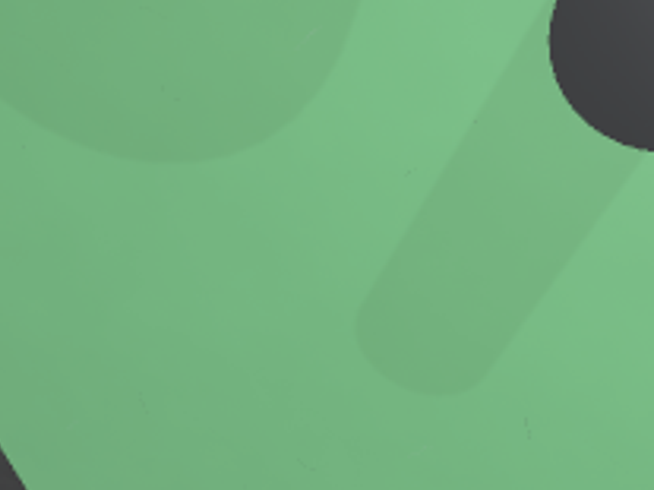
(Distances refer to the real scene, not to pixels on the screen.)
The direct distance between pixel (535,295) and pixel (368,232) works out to 6.3 cm.
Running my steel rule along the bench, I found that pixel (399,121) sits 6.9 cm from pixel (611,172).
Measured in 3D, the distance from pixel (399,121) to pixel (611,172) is 6.9 cm.
